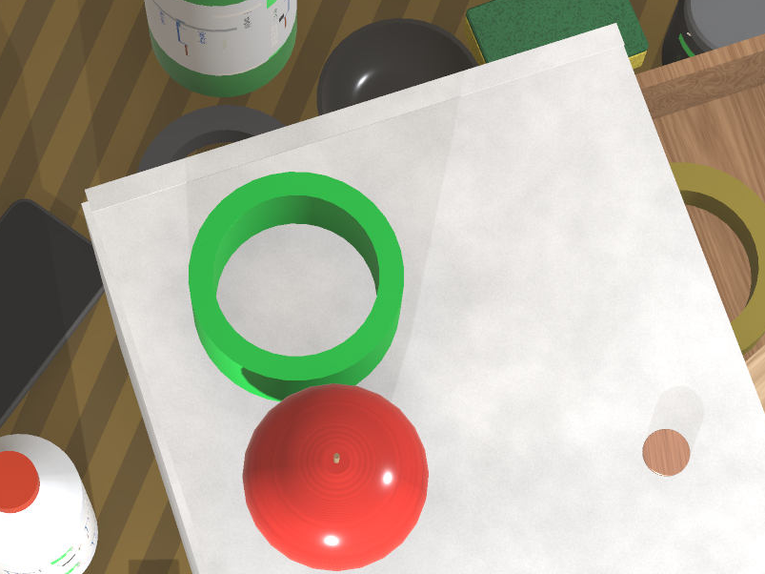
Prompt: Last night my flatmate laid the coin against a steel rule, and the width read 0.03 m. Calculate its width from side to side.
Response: 0.03 m

